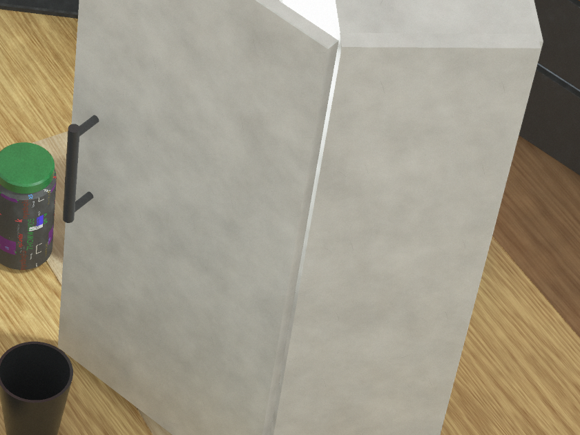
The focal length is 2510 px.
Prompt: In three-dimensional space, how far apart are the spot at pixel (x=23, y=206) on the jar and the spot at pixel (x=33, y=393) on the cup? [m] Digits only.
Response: 0.2

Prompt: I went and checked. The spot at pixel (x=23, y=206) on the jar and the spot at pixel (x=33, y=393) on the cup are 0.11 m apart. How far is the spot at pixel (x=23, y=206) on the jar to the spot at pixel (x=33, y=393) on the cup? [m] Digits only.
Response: 0.11

